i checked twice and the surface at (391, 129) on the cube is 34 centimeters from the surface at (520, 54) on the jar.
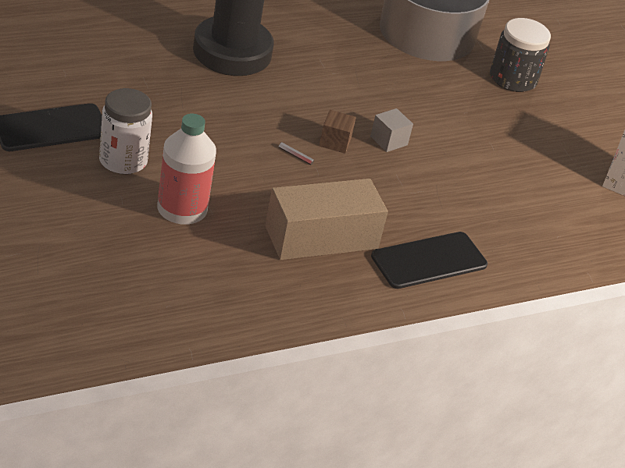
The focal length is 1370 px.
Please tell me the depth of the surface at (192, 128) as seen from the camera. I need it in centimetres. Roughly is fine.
About 209 centimeters
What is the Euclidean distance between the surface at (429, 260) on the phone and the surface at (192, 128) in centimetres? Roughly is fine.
About 44 centimeters
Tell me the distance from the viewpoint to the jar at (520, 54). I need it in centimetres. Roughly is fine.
About 256 centimeters
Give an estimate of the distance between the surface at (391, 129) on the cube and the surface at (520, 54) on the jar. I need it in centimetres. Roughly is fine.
34 centimeters
